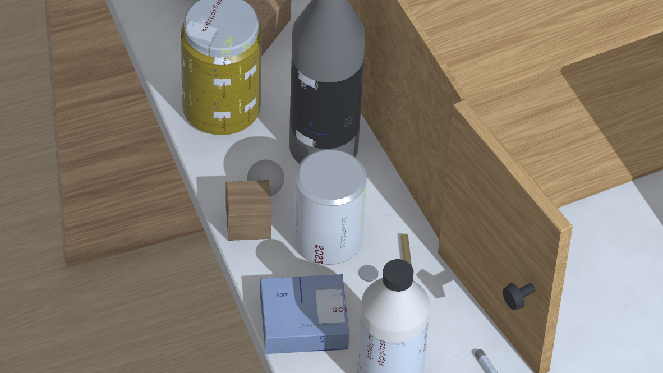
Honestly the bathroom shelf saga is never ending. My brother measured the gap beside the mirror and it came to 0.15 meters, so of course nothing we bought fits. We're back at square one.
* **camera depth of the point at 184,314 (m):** 3.93
